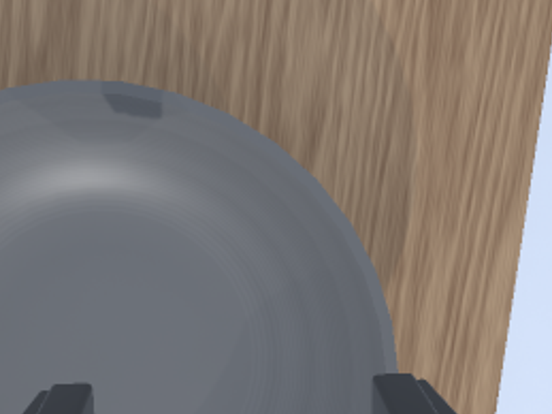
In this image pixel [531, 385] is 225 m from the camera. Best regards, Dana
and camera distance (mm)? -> Roughly 225 millimeters. The 225 m figure must have the wrong number or unit.
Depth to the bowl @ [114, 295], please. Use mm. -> About 205 millimeters
